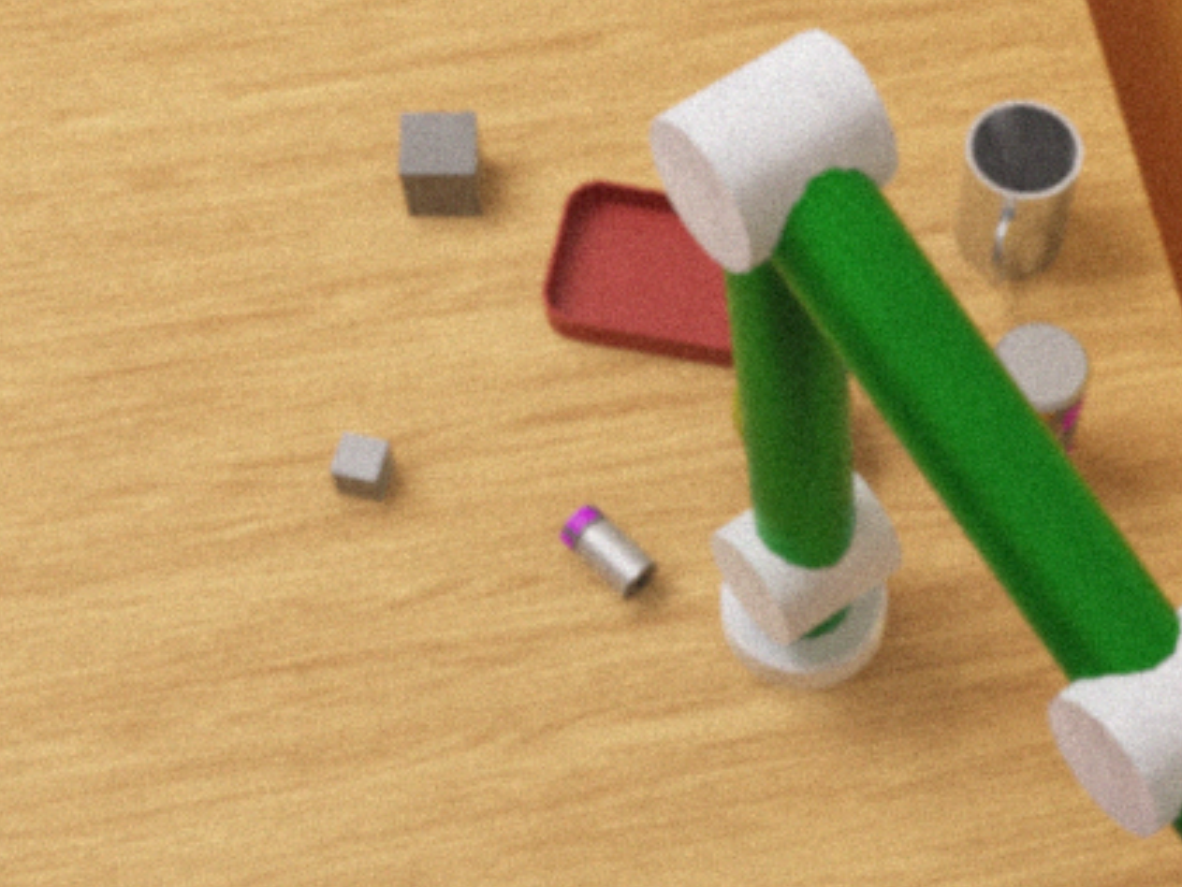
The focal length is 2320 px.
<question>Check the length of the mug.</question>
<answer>0.12 m.</answer>
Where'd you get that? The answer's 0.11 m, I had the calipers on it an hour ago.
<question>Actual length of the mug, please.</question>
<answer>0.11 m.</answer>
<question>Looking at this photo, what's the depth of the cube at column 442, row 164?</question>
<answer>1.45 m.</answer>
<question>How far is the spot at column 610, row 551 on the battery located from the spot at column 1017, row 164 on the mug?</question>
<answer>0.38 m.</answer>
